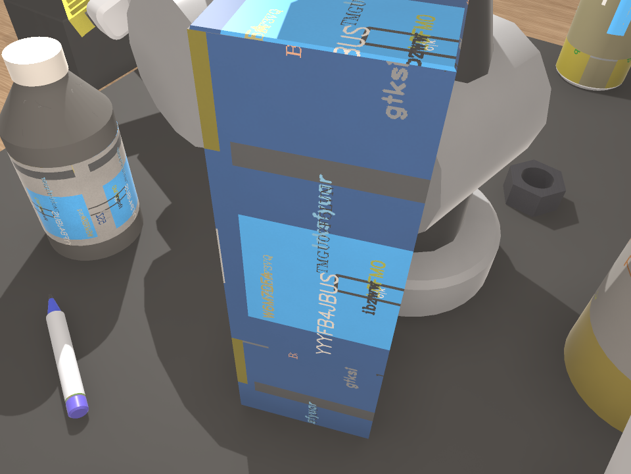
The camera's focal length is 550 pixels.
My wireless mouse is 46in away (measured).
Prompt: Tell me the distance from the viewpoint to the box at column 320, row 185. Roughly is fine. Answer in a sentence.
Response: Its depth is about 7in.

